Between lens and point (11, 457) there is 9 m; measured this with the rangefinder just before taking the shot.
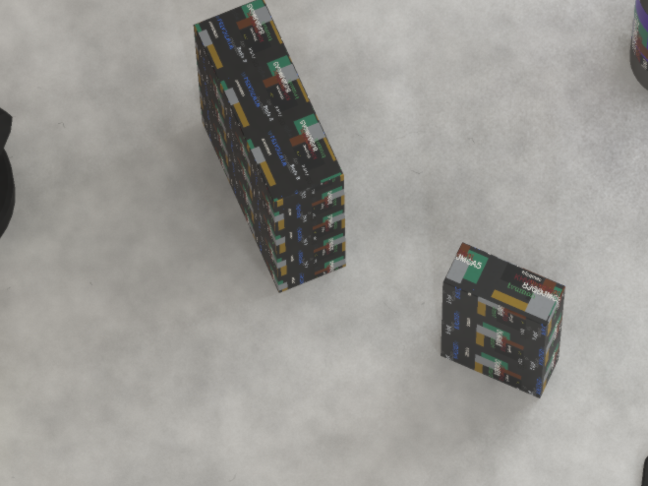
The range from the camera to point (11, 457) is 9 m.
